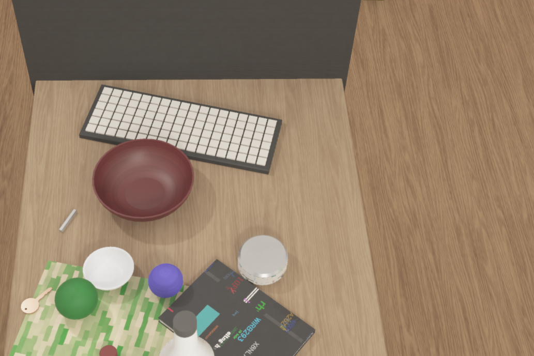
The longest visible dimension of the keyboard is 0.36 meters.
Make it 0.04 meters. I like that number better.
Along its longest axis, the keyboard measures 0.36 meters.
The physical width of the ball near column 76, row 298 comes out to 0.06 meters.
